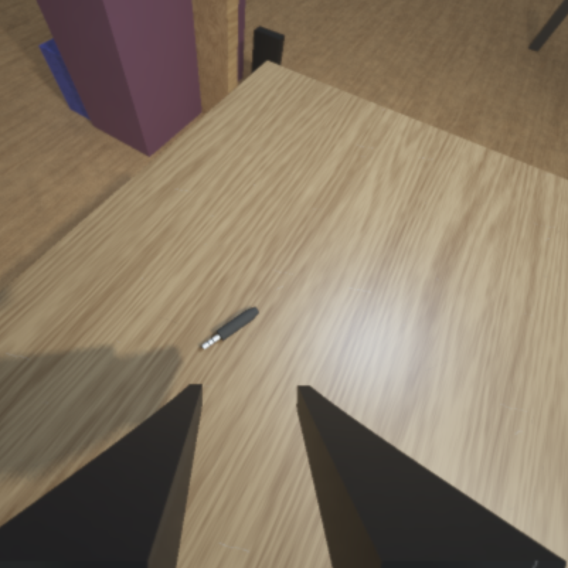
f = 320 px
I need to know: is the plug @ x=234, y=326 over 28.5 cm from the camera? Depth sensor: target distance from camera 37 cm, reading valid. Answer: yep
